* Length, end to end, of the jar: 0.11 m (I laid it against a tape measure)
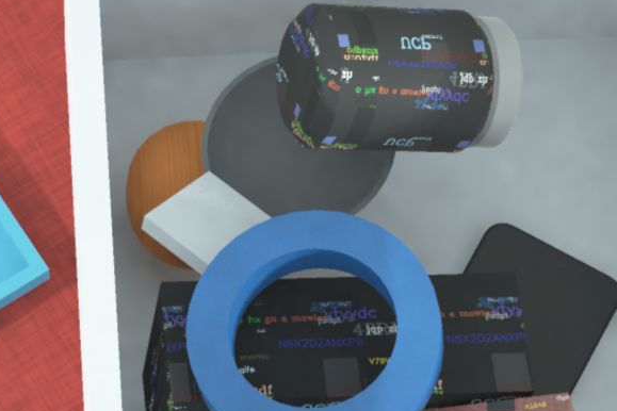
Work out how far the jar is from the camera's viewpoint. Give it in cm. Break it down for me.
Actual size = 11.0 cm (as stated)
Edges: (276, 74), (522, 82)
Apparent size = √((522 − 276)² + (82 − 74)²) = 246 px
Focal length ≈ 3130 px
Depth = focal length × actual size / apparent size = 3130 × 11.0 / 246 = 140.0 cm
